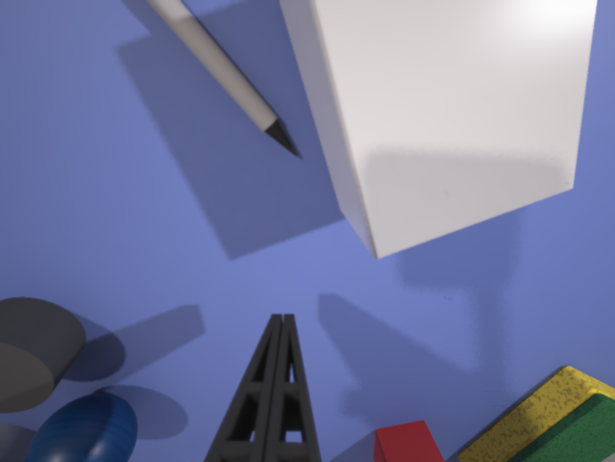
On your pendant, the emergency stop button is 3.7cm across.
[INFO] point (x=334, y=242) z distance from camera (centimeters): 12.4
